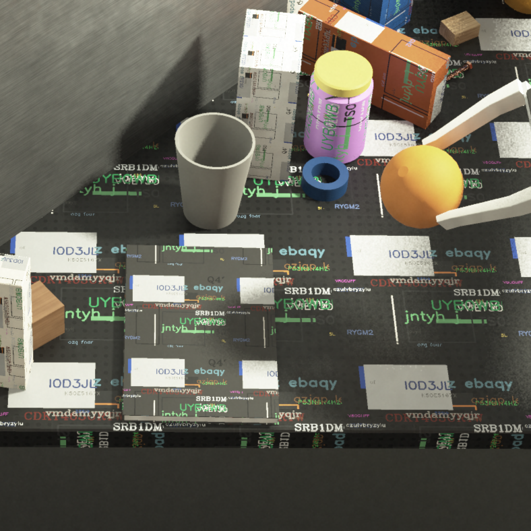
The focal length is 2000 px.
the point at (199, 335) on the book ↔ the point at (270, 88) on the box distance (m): 0.28
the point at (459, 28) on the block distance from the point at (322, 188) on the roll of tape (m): 0.33
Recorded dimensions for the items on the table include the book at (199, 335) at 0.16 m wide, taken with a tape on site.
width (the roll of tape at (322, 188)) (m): 0.05
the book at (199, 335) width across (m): 0.16
